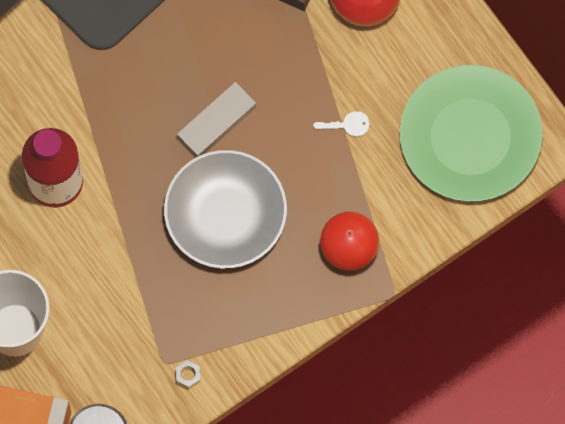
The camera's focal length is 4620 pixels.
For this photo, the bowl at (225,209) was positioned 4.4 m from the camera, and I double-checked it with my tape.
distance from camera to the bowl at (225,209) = 4.4 m
